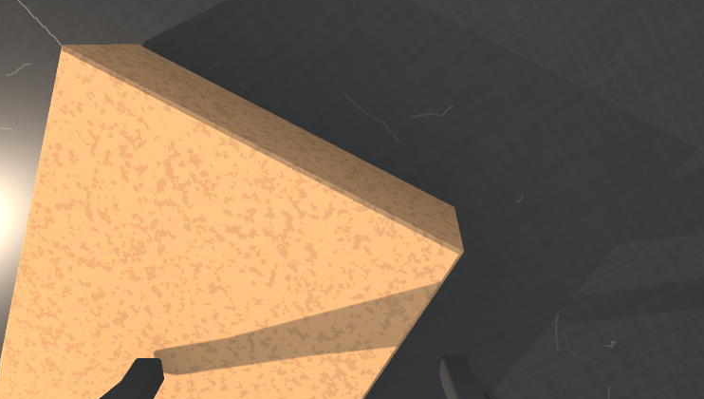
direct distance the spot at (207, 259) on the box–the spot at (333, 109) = 0.049 m
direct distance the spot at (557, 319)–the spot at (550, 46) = 0.073 m
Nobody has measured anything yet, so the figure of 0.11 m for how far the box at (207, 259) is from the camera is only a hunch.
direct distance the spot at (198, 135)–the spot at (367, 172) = 0.041 m
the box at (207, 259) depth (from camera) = 0.101 m
